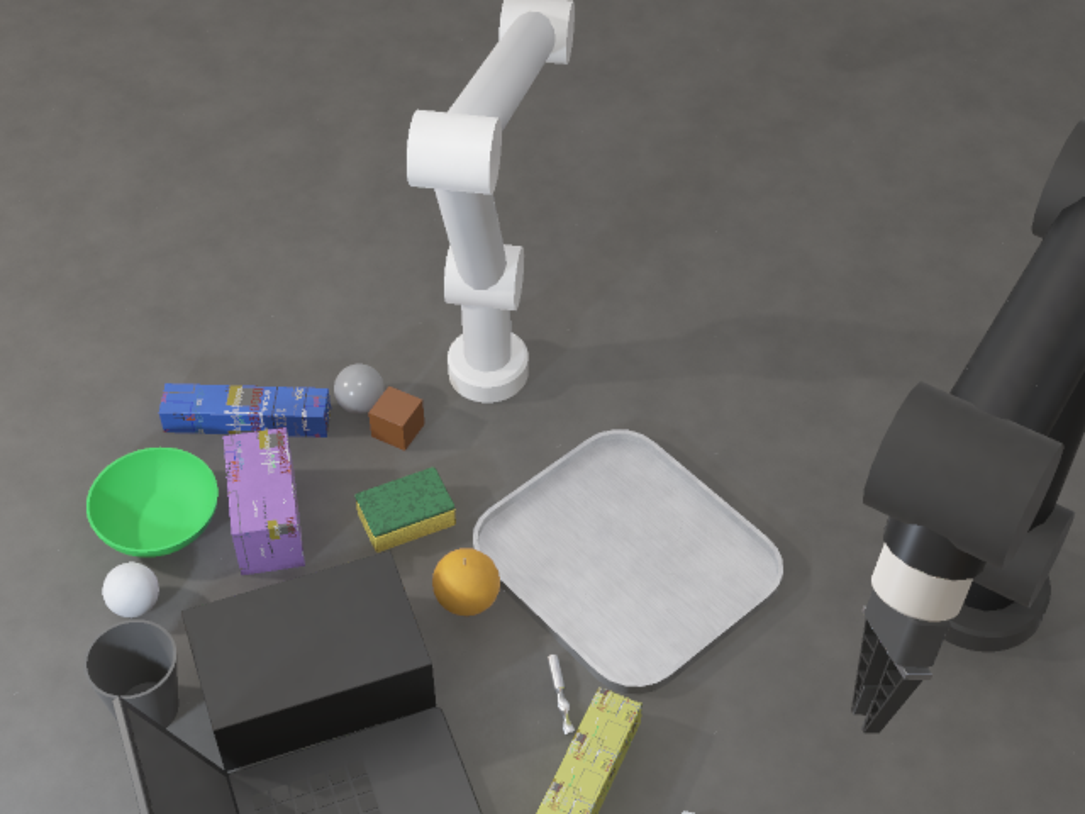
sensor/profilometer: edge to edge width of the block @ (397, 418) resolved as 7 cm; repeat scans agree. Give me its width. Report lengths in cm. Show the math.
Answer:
Real size ~ 7.0 cm (as stated)
No estimate is needed, so the answer is 7.0 cm.
